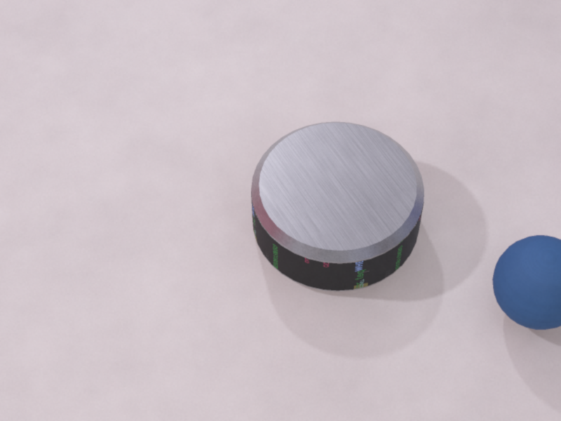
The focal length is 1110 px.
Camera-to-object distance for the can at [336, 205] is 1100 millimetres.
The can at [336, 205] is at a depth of 1100 millimetres.
